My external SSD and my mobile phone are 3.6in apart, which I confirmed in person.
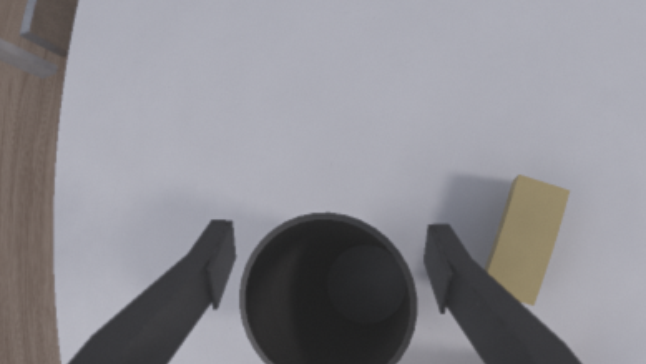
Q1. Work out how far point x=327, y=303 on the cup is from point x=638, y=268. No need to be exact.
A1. That's roughly 8in.

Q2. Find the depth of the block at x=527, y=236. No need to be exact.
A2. Estimated at 9in.

